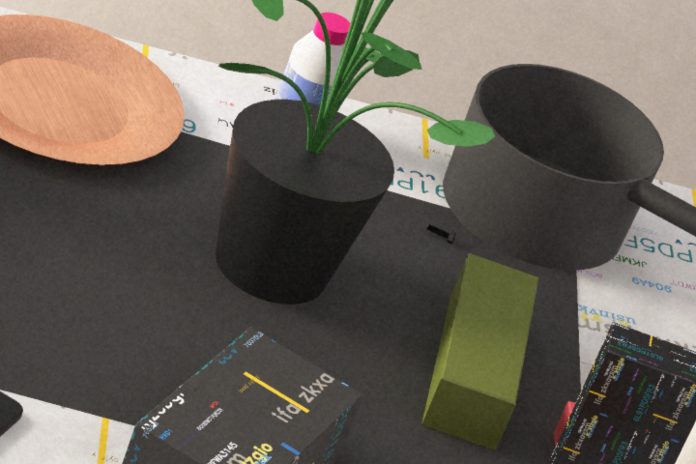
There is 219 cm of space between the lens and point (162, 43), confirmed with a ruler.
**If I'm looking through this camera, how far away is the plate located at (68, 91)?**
189 cm.

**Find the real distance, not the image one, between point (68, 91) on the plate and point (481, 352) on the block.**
34 cm.

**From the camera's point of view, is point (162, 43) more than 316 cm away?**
No.

